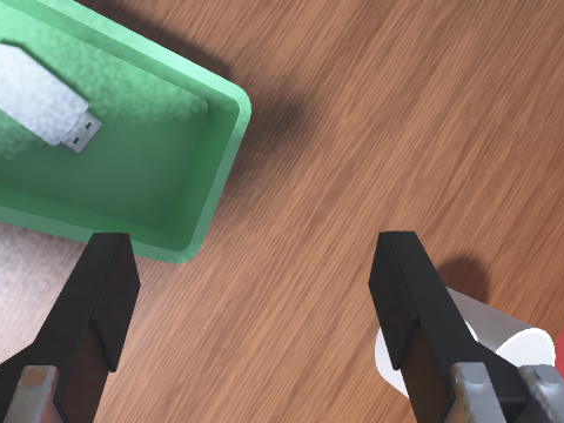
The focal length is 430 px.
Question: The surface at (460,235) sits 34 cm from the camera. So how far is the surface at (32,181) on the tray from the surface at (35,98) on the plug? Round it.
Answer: 4 cm

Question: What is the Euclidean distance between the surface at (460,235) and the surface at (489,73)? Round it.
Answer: 12 cm

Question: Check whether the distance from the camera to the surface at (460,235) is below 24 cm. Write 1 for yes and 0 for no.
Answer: 0

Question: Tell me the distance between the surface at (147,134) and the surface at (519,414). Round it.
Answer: 18 cm

